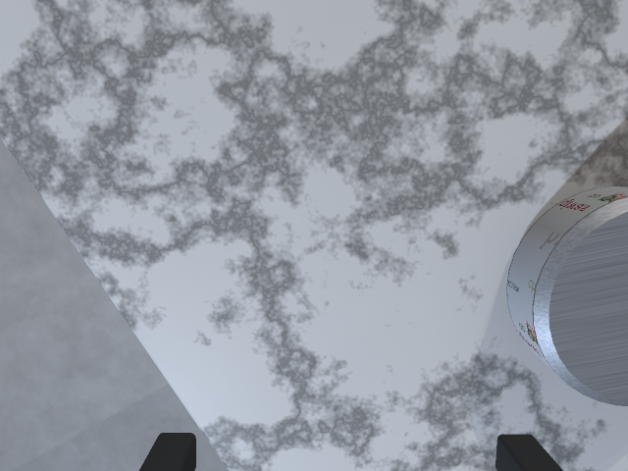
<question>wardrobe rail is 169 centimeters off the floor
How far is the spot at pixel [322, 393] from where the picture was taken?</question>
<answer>Approximately 22.6 centimeters.</answer>
